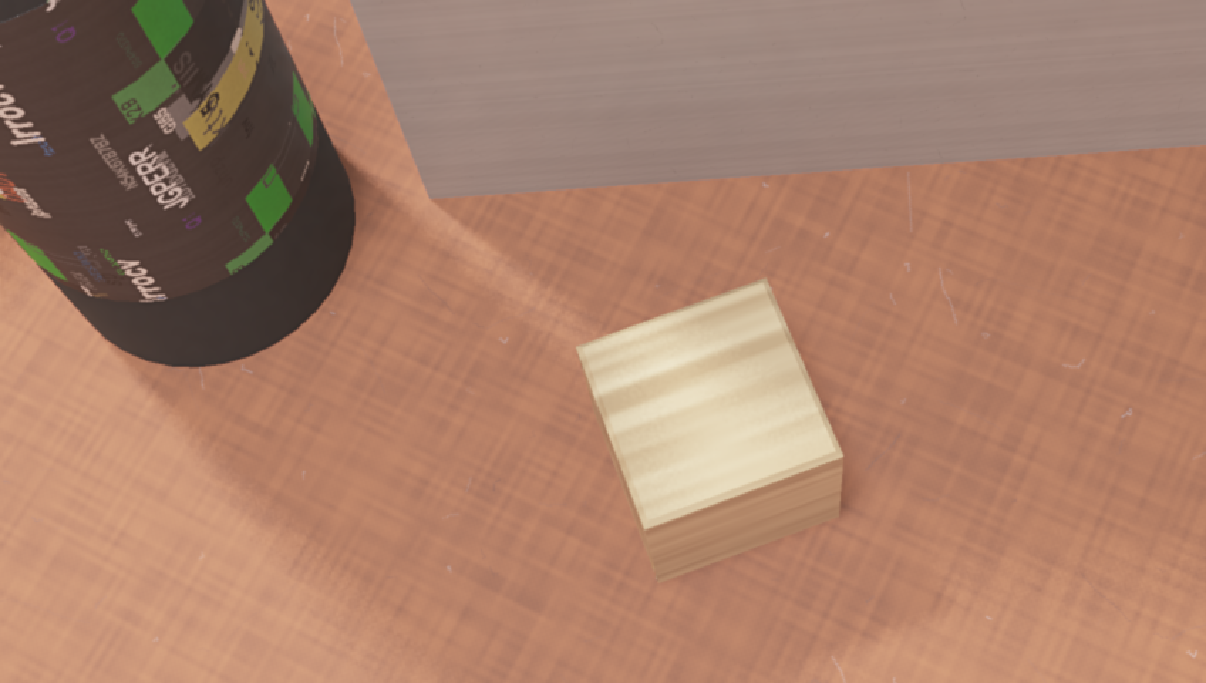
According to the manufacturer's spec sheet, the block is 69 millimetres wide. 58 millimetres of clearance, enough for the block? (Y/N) N
